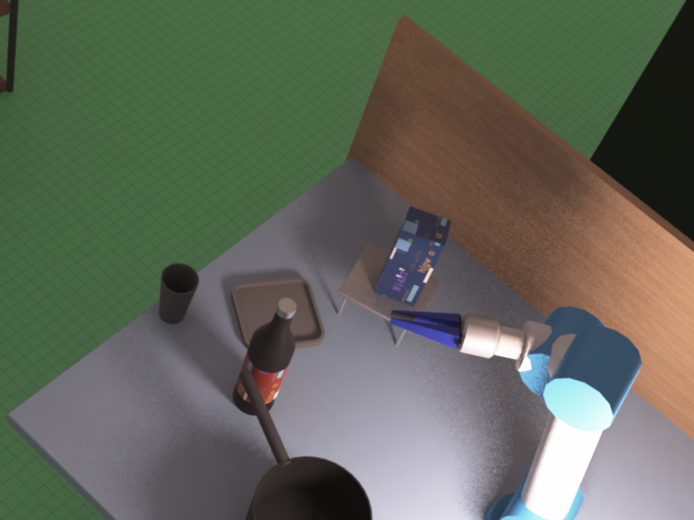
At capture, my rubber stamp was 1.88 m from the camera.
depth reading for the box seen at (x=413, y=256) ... 2.35 m
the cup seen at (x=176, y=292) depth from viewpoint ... 2.4 m
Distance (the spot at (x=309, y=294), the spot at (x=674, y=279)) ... 0.68 m
